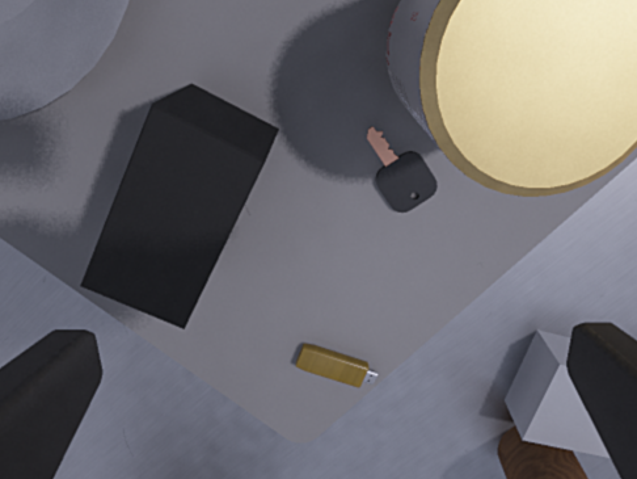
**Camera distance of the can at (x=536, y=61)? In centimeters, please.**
15.4 cm

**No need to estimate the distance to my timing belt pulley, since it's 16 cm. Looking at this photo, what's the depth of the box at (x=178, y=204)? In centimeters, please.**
21.8 cm

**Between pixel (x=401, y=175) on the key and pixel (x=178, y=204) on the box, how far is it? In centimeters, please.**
11 cm

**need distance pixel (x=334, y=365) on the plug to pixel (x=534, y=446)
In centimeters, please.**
12.5 cm

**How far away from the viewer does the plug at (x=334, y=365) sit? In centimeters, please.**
31.1 cm

